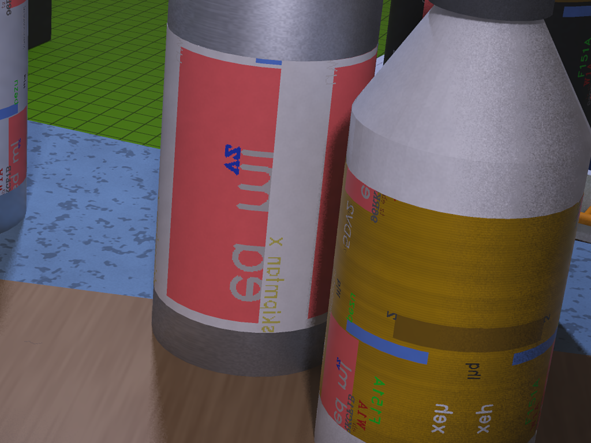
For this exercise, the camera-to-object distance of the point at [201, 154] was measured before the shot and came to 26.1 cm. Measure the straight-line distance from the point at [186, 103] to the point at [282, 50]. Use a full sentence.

The vector from the point at [186, 103] to the point at [282, 50] has a length of 2.5 cm.

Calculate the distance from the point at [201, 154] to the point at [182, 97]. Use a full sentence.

The direct distance between the point at [201, 154] and the point at [182, 97] works out to 1.3 cm.

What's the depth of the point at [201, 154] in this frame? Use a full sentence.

The camera is separated from the point at [201, 154] by 26.1 cm.

